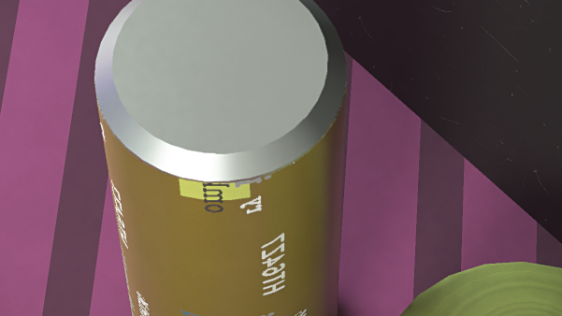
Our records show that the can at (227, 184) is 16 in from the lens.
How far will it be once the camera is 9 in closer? 7 in.
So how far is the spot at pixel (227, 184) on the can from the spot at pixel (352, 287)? Roughly 5 in.
